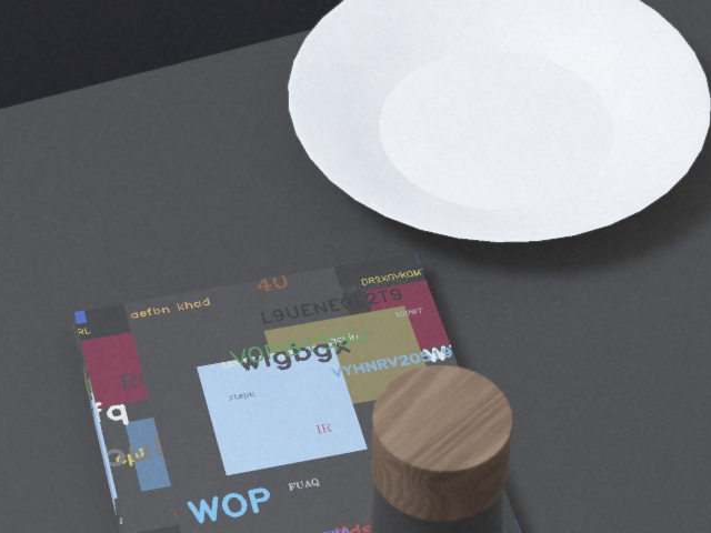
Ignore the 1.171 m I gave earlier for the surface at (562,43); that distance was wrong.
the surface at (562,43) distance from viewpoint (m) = 1.058
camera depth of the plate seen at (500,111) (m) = 1.033
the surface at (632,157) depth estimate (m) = 1.007
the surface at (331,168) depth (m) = 0.981
